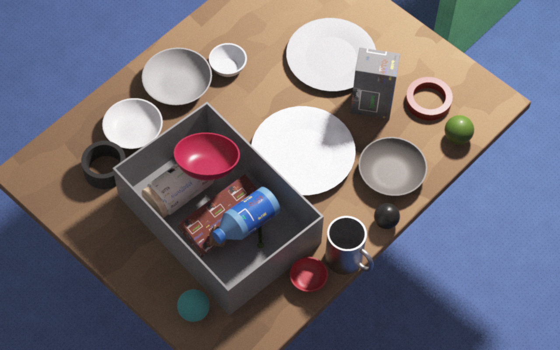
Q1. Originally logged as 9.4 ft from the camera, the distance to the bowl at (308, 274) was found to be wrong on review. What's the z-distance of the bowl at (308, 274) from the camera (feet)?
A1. 8.5

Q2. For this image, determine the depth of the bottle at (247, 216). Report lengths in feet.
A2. 8.2

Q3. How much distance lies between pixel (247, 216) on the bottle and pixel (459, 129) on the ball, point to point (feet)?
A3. 1.8

